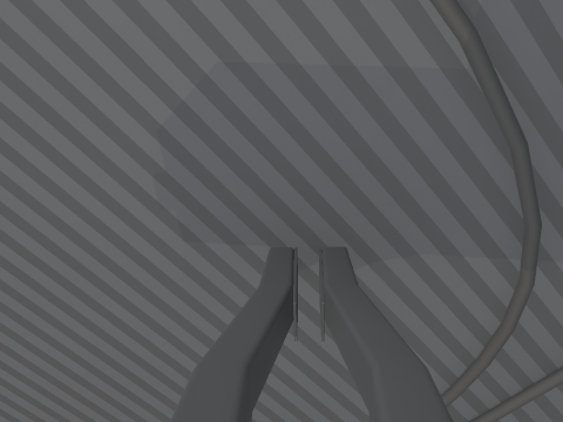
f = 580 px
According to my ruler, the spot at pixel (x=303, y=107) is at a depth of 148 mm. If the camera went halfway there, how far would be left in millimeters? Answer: 74
